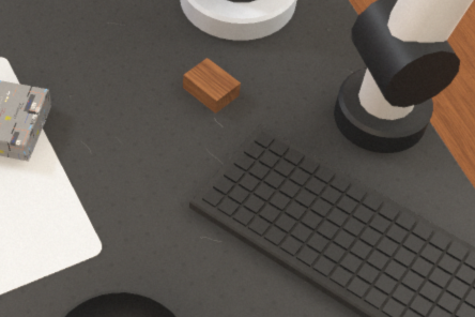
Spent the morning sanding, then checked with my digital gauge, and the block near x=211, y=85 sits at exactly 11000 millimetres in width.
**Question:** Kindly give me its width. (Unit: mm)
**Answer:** It looks closer to 58 millimetres, so I'd double-check that 11000 millimetres.

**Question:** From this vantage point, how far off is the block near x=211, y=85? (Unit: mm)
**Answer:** 910 millimetres

